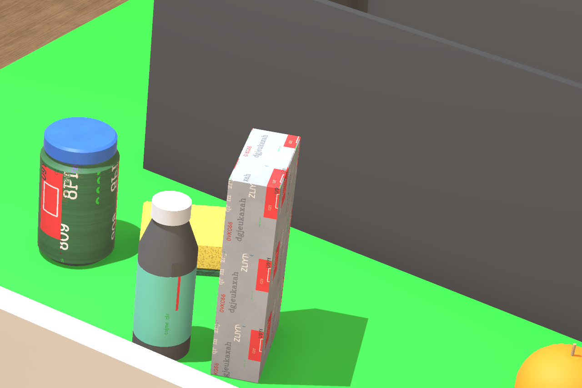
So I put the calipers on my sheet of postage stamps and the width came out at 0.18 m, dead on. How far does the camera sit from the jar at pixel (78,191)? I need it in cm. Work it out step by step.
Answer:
Real size ≈ 6.4 cm
Edge pixels: (39, 190), (117, 193)
Size in pixels = √((117 - 39)² + (193 - 190)²) = 78 px
Focal length ≈ 1680 px
Depth = focal length · real size / size in pixels = 1680 · 6.4 / 78 = 137.8 cm
